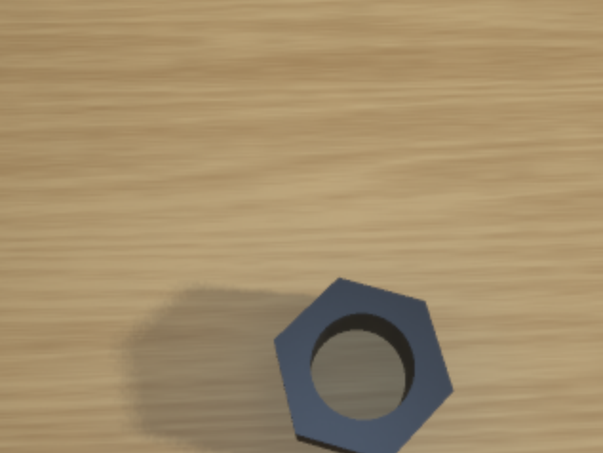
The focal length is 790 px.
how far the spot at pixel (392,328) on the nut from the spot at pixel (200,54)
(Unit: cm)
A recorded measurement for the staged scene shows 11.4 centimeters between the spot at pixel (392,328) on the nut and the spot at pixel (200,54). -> The answer is 11.4 centimetres.
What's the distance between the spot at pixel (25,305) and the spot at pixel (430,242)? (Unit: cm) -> Straight line: 12.1 centimetres.
